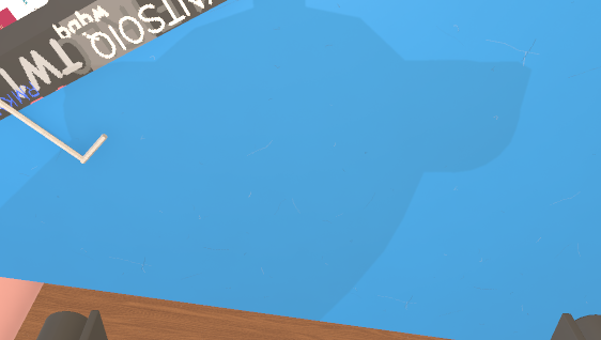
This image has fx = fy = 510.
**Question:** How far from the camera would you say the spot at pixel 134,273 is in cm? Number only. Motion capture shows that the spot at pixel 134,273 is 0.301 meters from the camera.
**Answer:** 30.1

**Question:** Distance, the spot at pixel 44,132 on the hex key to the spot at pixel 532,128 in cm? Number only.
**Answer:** 23.5

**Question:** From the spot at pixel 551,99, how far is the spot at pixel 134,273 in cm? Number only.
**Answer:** 24.1

